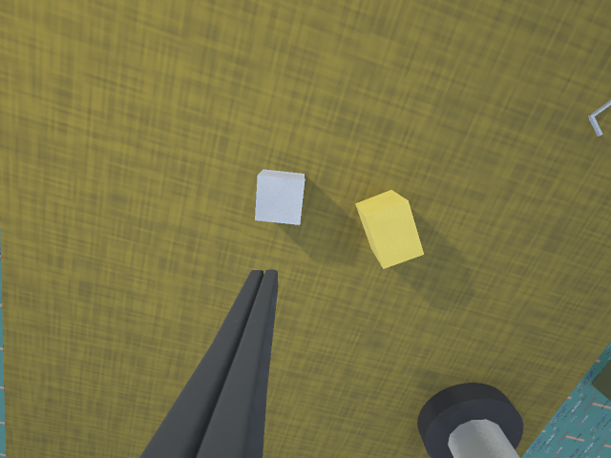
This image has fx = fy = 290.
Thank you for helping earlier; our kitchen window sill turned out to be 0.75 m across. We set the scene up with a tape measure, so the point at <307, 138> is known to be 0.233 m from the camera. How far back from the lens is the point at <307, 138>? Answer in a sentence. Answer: The depth is 0.233 m.
